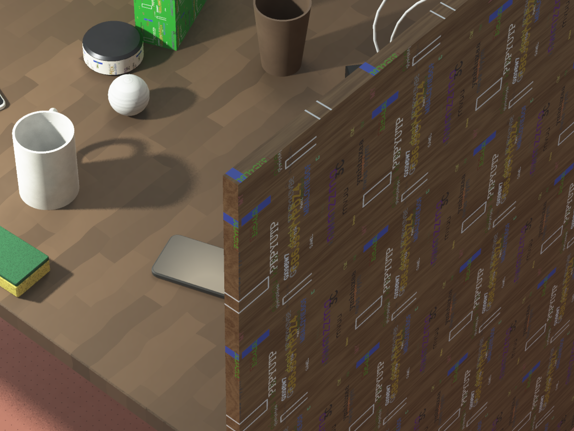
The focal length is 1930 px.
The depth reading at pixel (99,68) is 2.71 metres.
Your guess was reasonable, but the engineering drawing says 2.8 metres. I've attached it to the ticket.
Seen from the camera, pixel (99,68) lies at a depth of 2.8 metres.
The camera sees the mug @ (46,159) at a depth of 2.55 metres.
